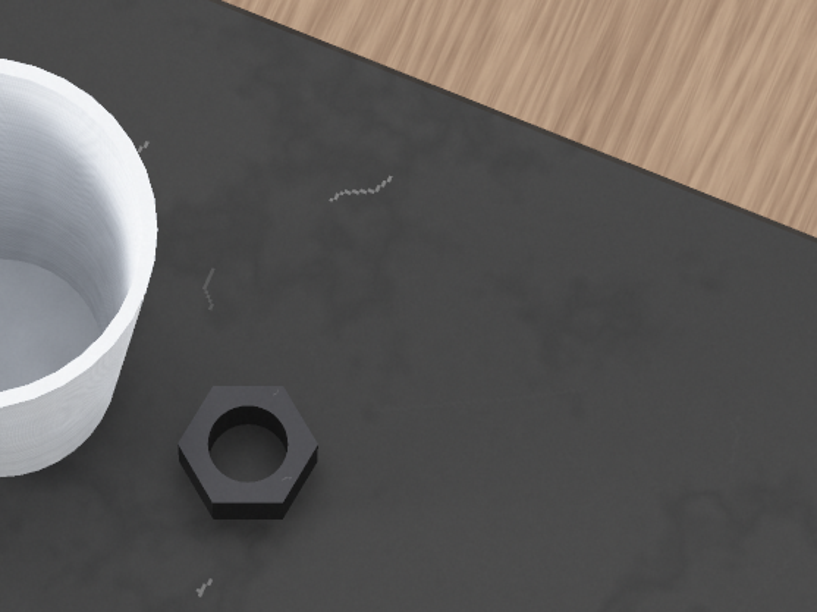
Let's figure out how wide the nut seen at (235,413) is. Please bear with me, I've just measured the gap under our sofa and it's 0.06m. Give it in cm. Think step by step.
Depth ≈ 80.8 cm
Endpoints: (179, 452), (317, 452)
Size in the image = 317 − 179 = 138 px
Focal length ≈ 3840 px
Physical size = depth × size in the image ÷ focal length = 80.8 × 138 ÷ 3840 = 2.9 cm
